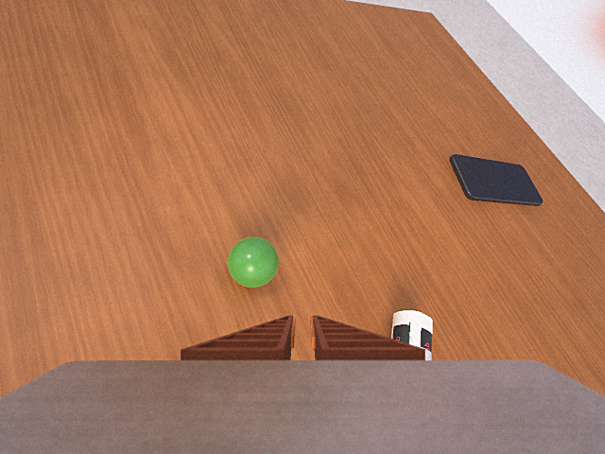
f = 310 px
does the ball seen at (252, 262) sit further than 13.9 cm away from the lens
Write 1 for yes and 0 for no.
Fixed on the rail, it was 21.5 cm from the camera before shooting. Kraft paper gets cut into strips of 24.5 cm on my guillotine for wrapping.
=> 1
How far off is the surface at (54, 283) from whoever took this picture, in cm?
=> 19.9 cm
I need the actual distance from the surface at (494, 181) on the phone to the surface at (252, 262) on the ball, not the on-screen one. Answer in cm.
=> 37.5 cm
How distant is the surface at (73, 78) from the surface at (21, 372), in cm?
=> 24 cm
